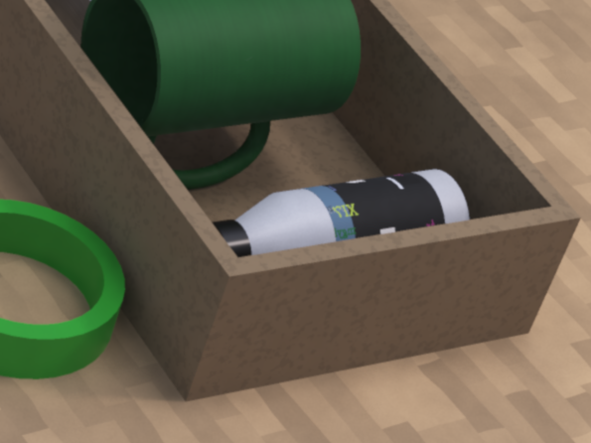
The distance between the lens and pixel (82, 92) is 1158 mm.
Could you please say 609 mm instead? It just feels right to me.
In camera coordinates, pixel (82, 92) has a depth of 1158 mm.
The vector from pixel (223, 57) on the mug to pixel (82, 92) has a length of 68 mm.
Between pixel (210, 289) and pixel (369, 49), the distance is 246 mm.
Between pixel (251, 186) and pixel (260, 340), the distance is 154 mm.
